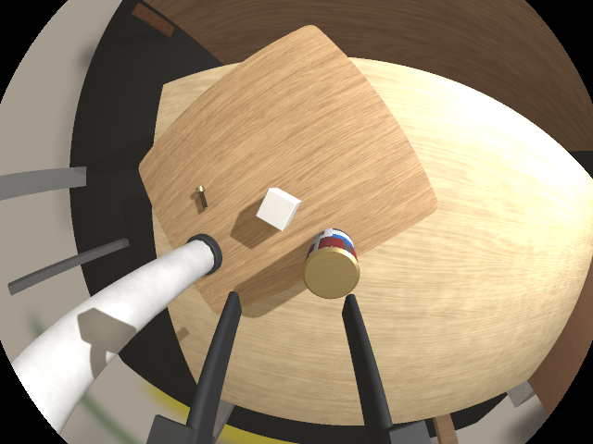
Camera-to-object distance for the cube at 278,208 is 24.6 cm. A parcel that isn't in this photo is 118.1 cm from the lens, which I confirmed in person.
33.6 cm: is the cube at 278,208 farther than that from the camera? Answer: nope
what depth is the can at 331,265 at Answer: approximately 19.4 cm
